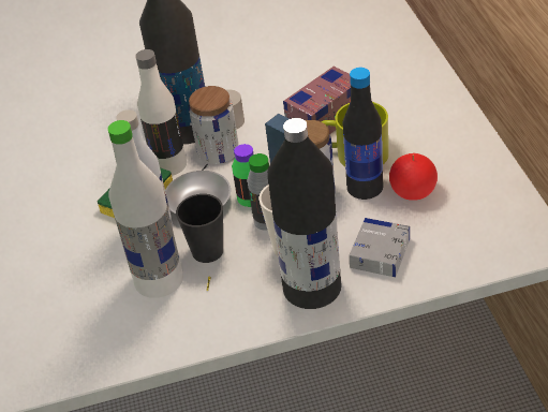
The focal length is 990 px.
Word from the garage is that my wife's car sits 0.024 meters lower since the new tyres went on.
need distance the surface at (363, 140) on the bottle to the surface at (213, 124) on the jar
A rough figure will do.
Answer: 0.3 meters
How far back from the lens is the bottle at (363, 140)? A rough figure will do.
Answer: 1.5 meters
